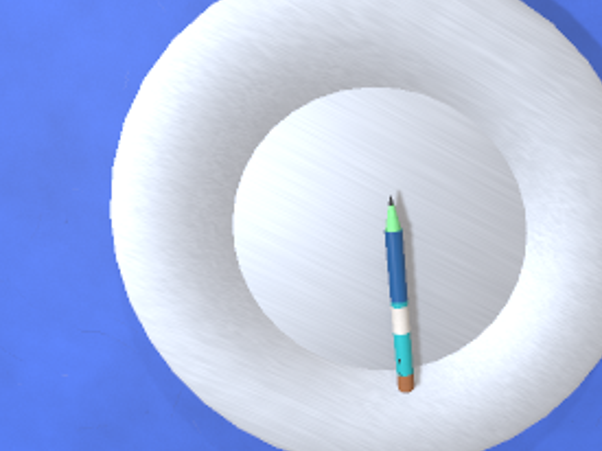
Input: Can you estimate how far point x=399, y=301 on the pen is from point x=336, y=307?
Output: The distance is about 1.2 inches.
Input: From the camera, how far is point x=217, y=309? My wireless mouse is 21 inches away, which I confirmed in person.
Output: That's 13.9 inches.
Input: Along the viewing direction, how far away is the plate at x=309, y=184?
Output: Depth: 13.2 inches.
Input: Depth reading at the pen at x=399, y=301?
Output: The camera is 13.1 inches from the pen at x=399, y=301.
